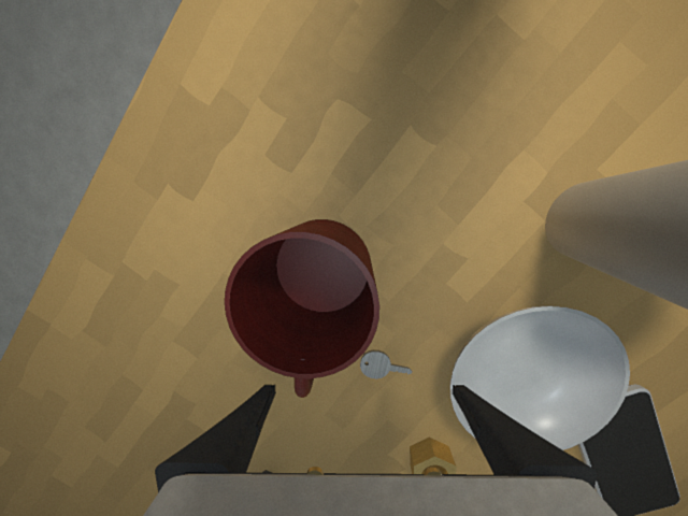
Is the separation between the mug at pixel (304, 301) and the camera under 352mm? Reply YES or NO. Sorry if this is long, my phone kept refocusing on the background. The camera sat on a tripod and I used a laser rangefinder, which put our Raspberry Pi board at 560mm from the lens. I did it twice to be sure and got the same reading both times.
YES

